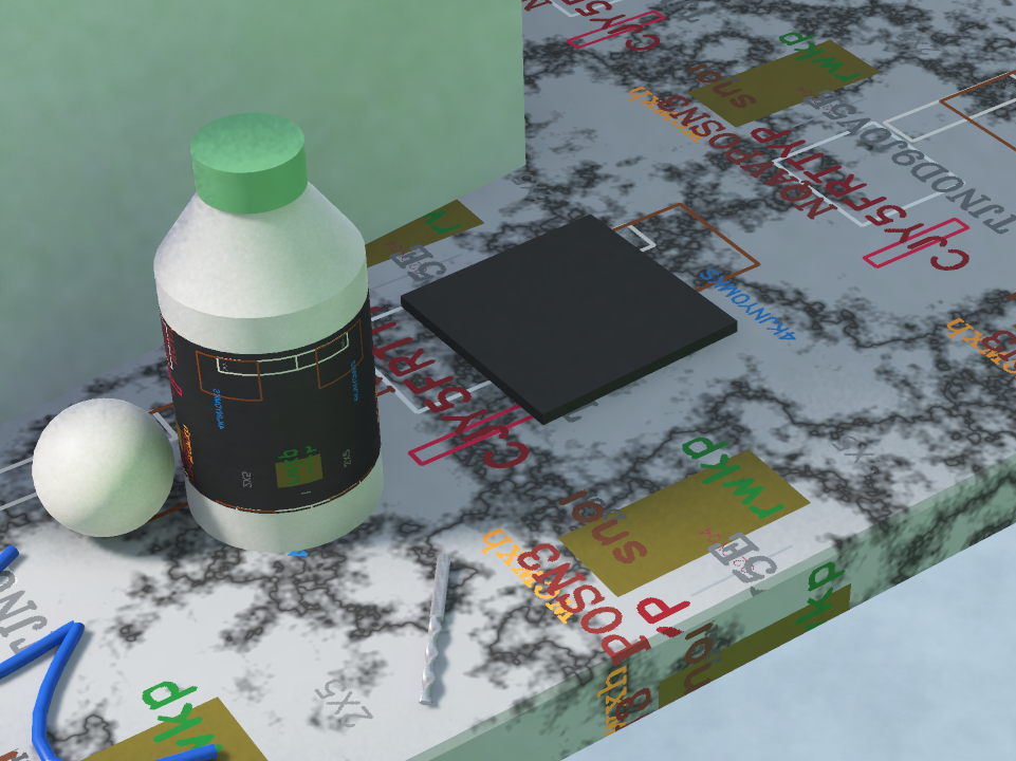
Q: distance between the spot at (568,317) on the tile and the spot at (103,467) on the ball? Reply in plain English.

Around 17 cm, point to point.

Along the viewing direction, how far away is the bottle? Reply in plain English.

Roughly 62.2 cm.

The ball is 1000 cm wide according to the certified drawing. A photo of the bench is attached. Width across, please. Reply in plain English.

1000 cm can't be right. It looks like about 3.9 cm.

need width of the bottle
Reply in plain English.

Something like 5.6 cm.

